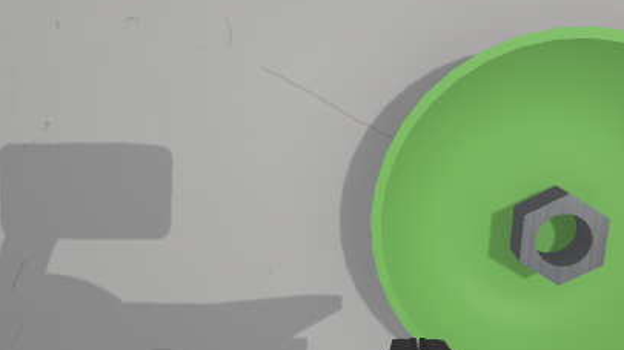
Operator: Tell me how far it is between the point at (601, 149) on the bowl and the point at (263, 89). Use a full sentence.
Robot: The 3D distance between the point at (601, 149) on the bowl and the point at (263, 89) comes to 11cm.
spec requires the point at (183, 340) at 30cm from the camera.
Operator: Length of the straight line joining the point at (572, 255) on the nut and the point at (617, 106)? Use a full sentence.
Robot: Going straight from the point at (572, 255) on the nut to the point at (617, 106) covers 5cm.
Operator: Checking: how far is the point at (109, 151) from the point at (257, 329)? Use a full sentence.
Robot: Between the point at (109, 151) and the point at (257, 329), the distance is 8cm.
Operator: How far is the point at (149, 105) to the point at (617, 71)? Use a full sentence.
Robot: The distance from the point at (149, 105) to the point at (617, 71) is 15cm.
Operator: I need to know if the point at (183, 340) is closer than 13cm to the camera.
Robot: No
